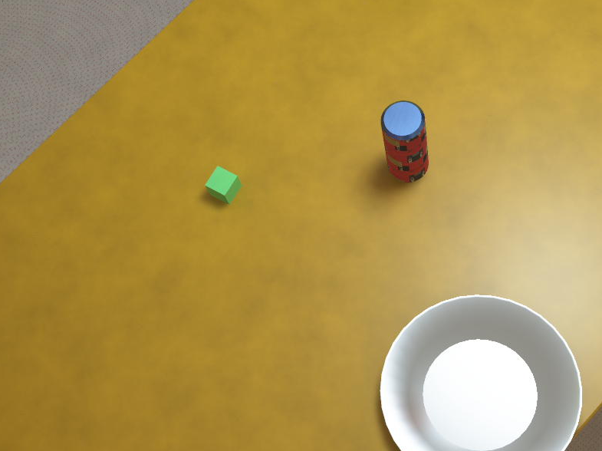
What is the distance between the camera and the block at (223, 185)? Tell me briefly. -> 147 cm from the camera.
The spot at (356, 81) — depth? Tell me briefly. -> It's about 153 cm away.
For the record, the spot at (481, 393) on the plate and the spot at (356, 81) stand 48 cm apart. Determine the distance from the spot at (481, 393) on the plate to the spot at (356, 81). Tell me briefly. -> Based on your figure, 48 cm.
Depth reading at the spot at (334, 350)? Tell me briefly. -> The camera is 148 cm from the spot at (334, 350).
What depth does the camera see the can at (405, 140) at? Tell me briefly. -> That's 142 cm.
